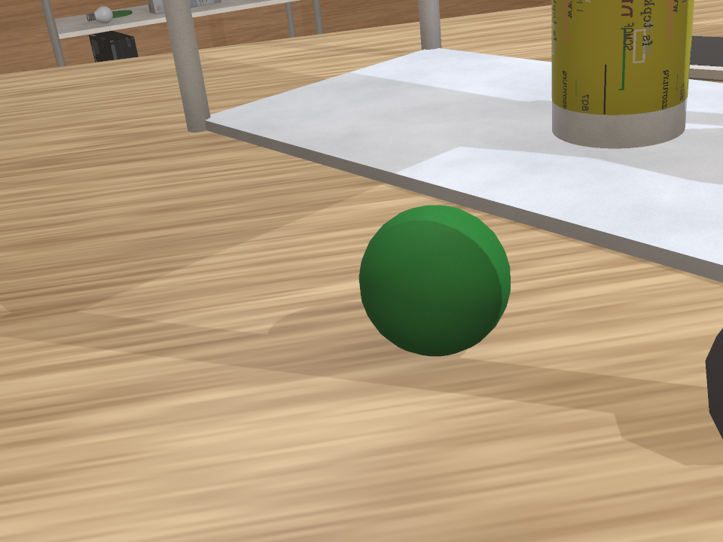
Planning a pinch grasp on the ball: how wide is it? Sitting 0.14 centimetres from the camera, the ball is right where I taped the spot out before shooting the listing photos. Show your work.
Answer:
0.14 centimetres can't be right, so I'll go by the picture.
Depth ≈ 23.3 cm
Endpoints: (367, 247), (502, 314)
Size in pixels = √((502 - 367)² + (314 - 247)²) = 151 px
Focal length ≈ 850 px
Physical size = depth · size in pixels / focal length = 23.3 · 151 / 850 = 4.1 cm
